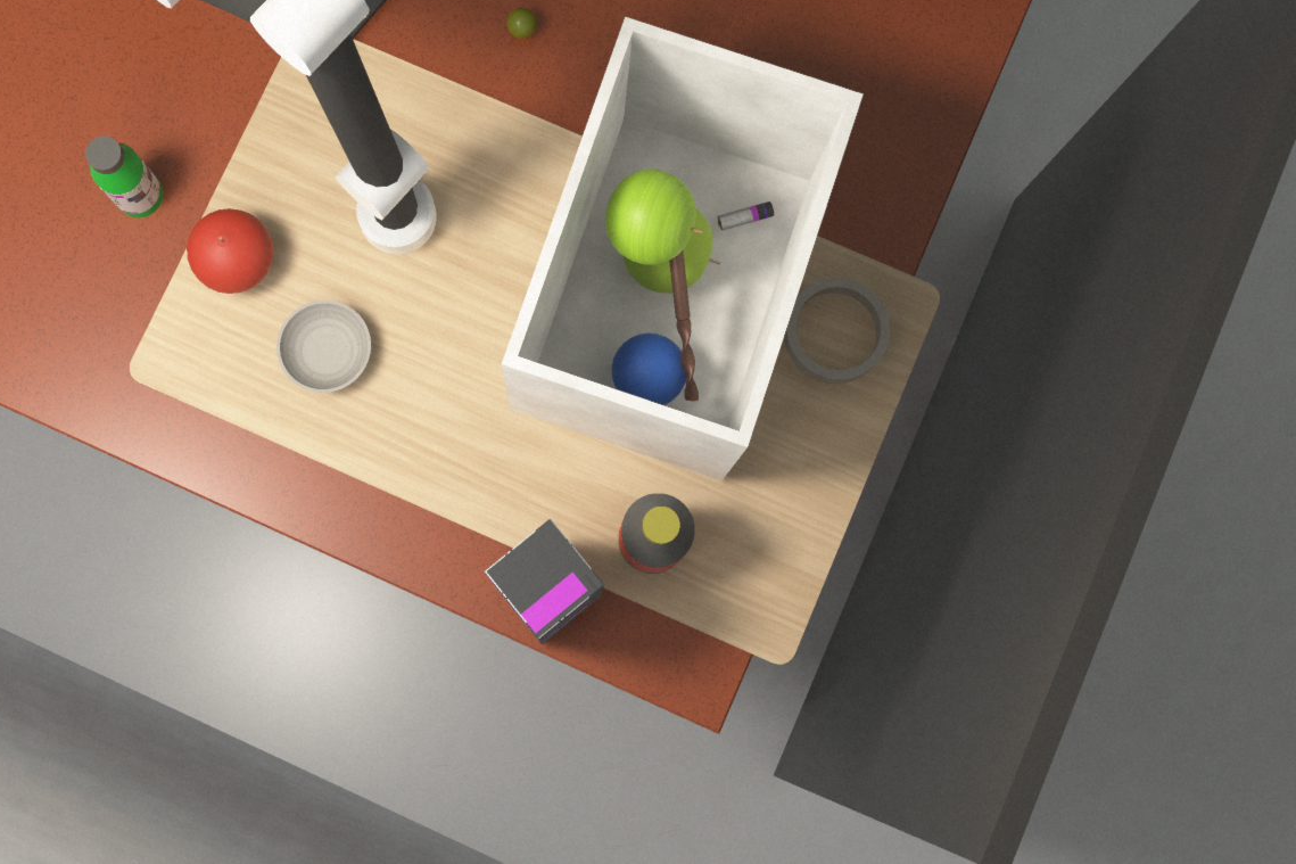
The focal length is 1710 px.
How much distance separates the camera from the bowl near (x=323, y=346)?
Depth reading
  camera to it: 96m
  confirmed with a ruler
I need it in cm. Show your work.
96m can't be right, so I'll go by the picture.
Real span ~ 8.3 cm
Endpoints: (277, 346), (370, 346)
Apparent span = 370 - 277 = 93 px
Distance from the camera = focal length * real span / apparent span = 1710 * 8.3 / 93 = 152.6 cm
